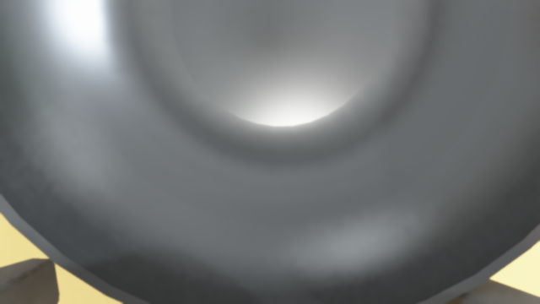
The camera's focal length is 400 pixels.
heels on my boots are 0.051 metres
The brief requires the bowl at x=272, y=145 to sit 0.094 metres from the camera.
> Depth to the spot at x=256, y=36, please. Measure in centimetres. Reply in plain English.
The spot at x=256, y=36 is at a depth of 11.3 cm.
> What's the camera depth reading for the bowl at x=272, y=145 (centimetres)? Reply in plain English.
The camera depth at the bowl at x=272, y=145 is 12 cm.
